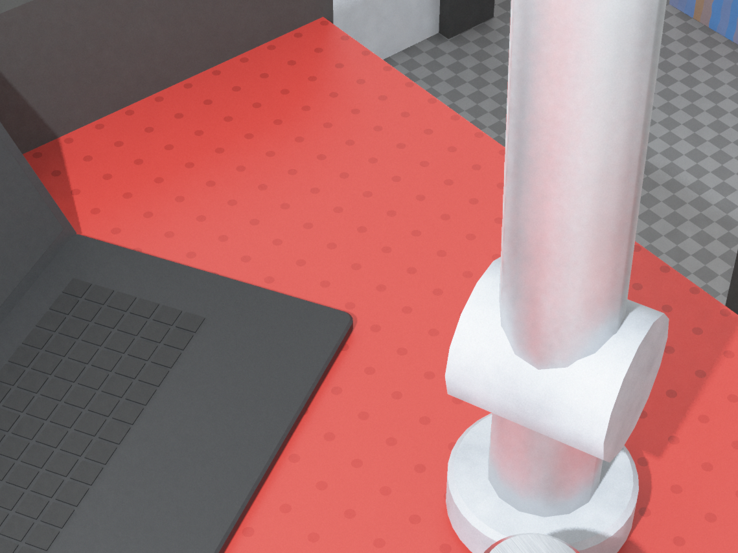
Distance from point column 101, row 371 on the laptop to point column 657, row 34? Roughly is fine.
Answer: Close to 52 cm.
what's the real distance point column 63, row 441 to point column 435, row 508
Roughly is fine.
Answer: It comes to 26 cm.
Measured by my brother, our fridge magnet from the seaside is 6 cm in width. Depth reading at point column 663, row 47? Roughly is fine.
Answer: 299 cm.
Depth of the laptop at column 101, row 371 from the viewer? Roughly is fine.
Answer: The laptop at column 101, row 371 sits about 110 cm away.
